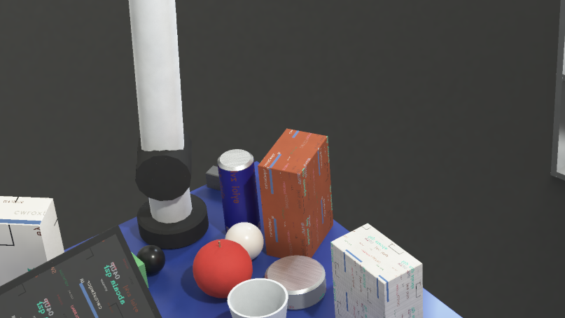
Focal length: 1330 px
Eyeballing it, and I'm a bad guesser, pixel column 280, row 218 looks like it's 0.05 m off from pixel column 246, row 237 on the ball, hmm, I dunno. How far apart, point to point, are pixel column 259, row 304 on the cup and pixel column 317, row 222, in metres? 0.19 m
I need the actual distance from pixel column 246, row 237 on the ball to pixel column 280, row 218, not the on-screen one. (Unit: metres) 0.06 m
